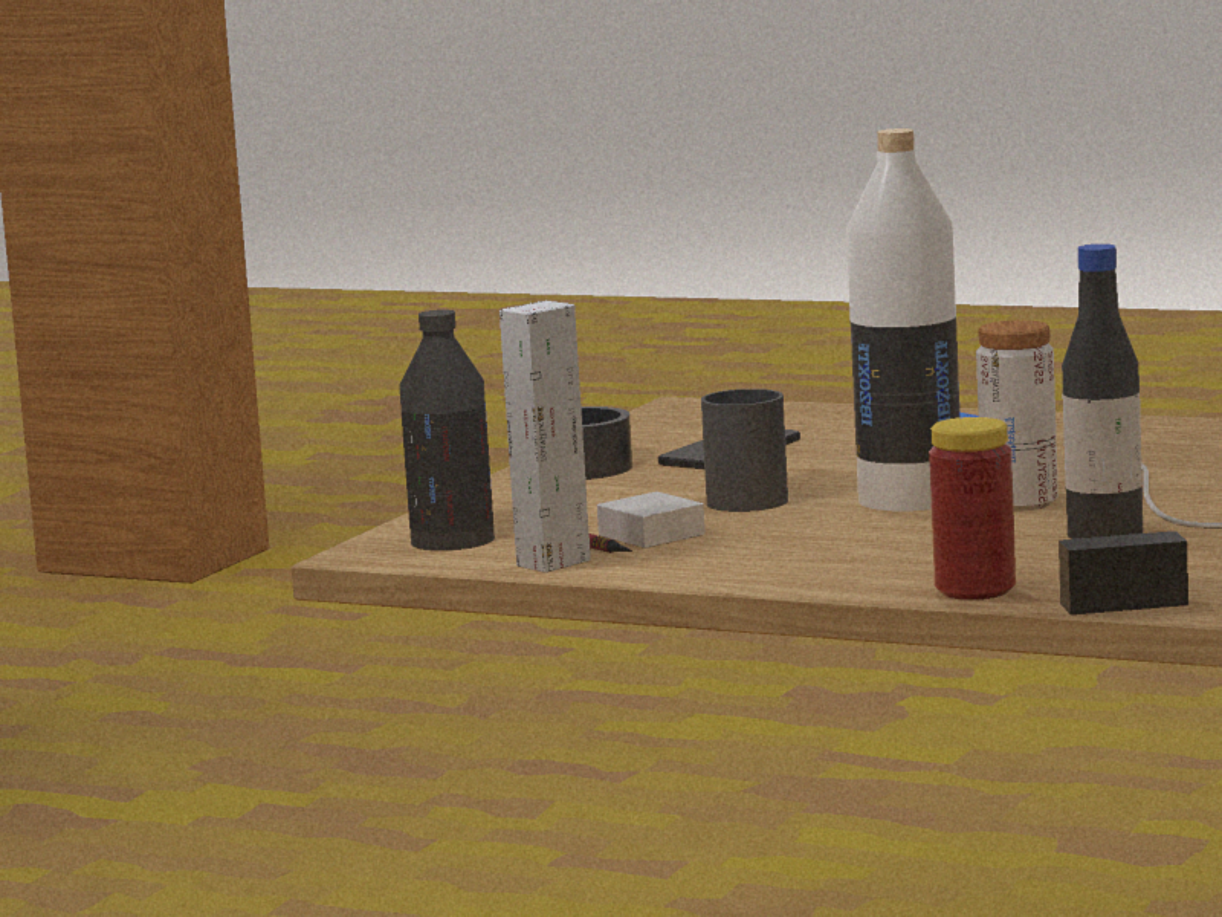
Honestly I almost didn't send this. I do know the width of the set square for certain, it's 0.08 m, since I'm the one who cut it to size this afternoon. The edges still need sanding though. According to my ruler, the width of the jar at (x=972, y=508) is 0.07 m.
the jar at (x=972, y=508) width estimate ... 0.07 m
